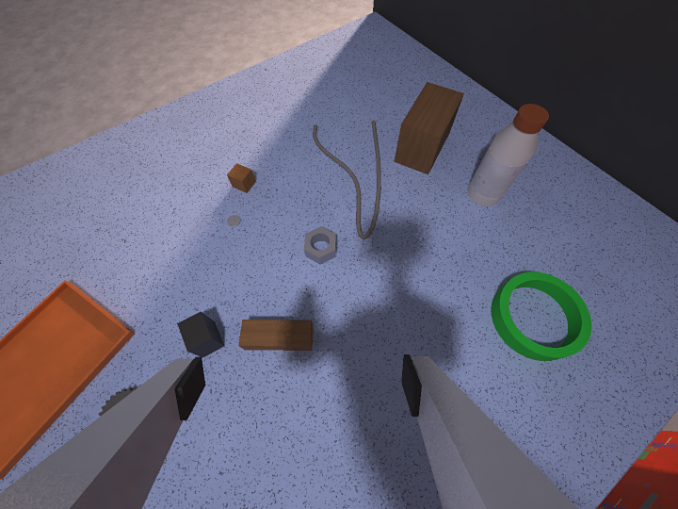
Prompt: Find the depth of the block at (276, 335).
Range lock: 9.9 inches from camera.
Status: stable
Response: 9.9 inches

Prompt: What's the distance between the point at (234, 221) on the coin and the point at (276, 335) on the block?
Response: 5.1 inches

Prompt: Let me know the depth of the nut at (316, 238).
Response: 11.9 inches

